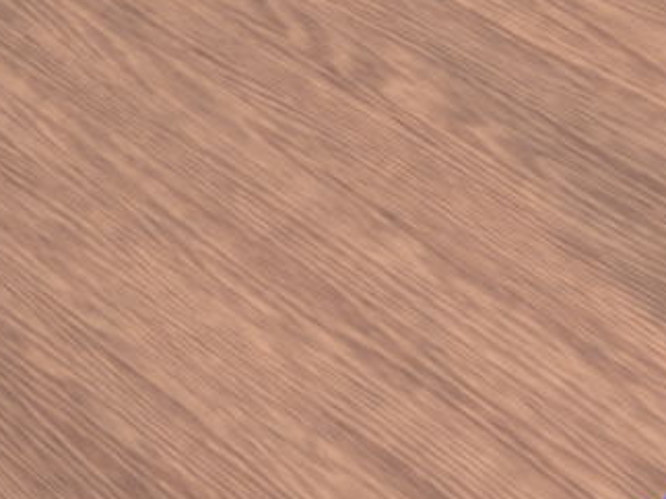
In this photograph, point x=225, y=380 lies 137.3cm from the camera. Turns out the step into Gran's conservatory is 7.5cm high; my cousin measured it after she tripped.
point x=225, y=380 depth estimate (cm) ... 137.3
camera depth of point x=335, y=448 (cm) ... 128.6
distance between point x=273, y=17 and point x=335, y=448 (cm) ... 75.2
